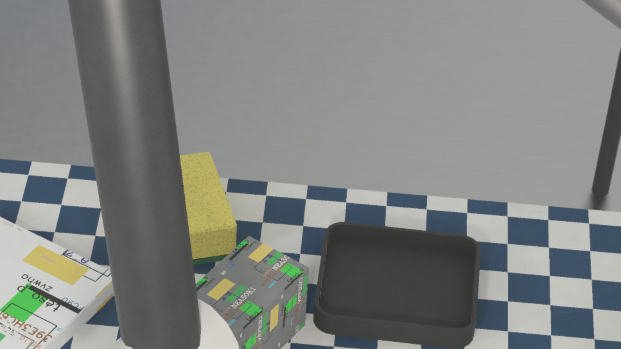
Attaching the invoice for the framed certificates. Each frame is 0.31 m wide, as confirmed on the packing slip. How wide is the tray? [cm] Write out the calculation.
Depth: about 171.0 cm
Edge pixels: (318, 276), (478, 293)
Apparent span = sqrt((478 - 318)^2 + (293 - 276)^2) = 161 px
Focal length: about 1980 px
True span = depth * apparent span / focal length = 171.0 * 161 / 1980 = 13.9 cm
